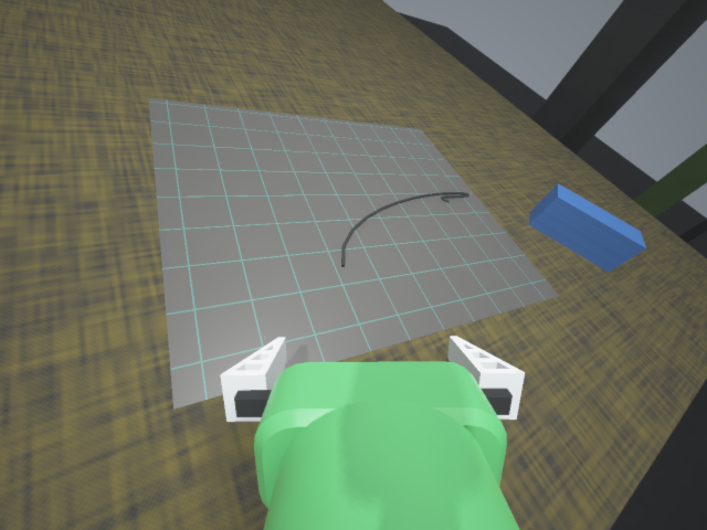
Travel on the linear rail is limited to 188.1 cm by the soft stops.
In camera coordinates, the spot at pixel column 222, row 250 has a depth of 25.9 cm.
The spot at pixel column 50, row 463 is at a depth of 15.2 cm.
